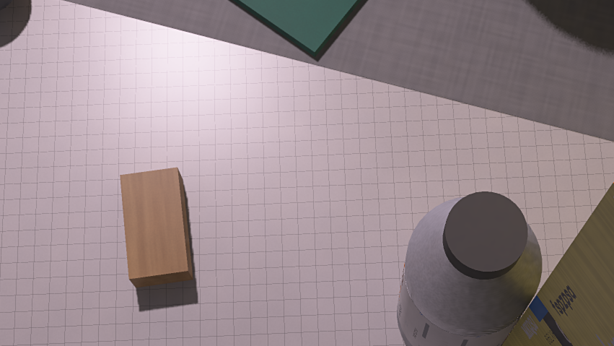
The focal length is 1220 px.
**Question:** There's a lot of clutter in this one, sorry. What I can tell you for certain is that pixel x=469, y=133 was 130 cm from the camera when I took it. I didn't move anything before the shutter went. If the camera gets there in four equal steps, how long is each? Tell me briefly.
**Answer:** That comes to 32.5 cm.

